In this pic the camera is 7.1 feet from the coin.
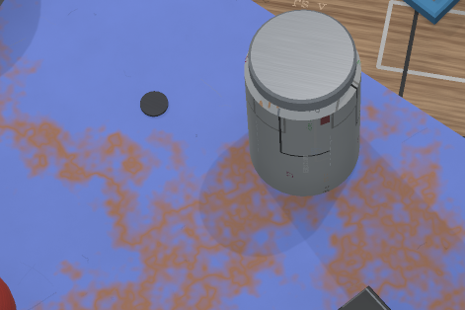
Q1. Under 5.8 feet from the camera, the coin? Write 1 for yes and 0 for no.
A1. 0

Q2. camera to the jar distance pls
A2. ~6.4 feet

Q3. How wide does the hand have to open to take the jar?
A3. ~0.3 feet

